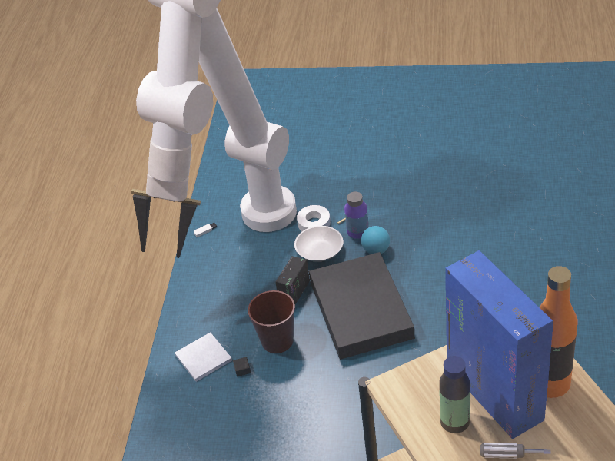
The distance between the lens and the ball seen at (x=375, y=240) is 2.1 m.
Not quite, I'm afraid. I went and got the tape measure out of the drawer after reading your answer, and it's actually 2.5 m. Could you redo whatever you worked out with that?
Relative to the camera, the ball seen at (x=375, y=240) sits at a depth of 2.5 m.
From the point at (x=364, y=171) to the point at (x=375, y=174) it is 0.03 m.
